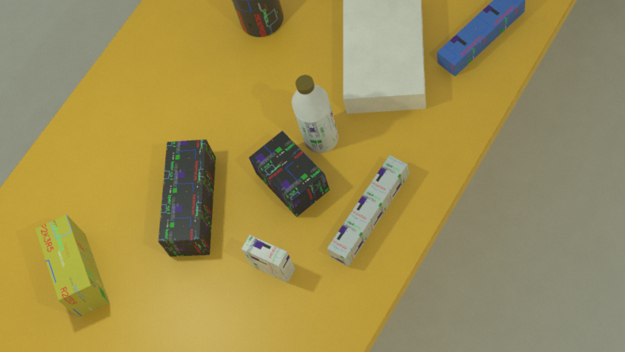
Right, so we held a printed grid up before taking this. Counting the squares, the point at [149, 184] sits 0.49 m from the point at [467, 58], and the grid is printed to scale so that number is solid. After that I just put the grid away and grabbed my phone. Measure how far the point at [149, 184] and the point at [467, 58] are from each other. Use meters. Using the given value, 0.49 m.
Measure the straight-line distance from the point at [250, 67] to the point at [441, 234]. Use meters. 0.56 m
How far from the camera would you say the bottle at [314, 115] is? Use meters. Depth: 1.27 m.
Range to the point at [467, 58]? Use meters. 1.38 m from the camera.
